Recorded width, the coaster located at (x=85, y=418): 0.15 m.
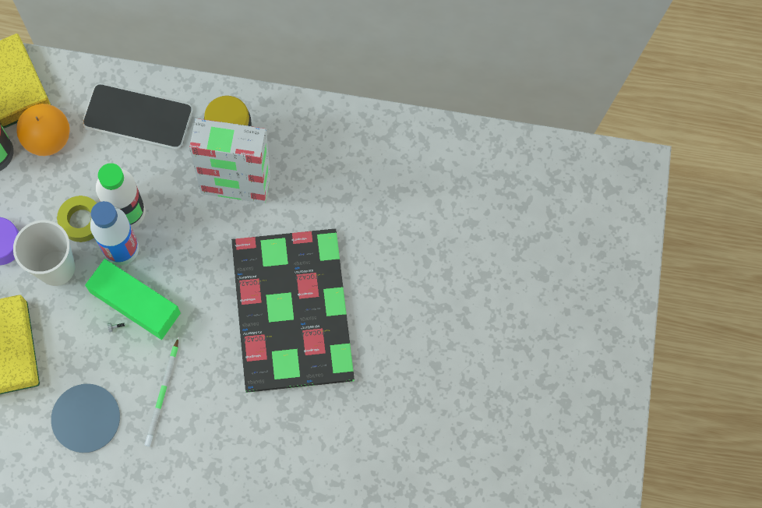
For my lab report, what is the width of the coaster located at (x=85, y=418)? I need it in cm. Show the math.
True span = 15.0 cm (your figure)
Answer: 15.0 cm
